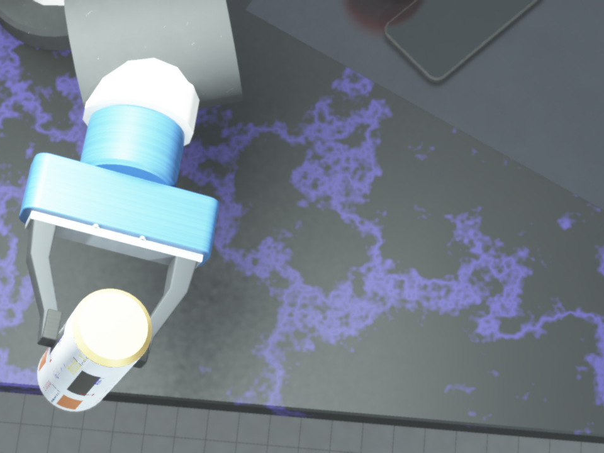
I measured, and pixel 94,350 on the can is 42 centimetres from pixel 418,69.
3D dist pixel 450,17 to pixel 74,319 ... 45 centimetres
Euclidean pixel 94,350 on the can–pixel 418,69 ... 42 centimetres
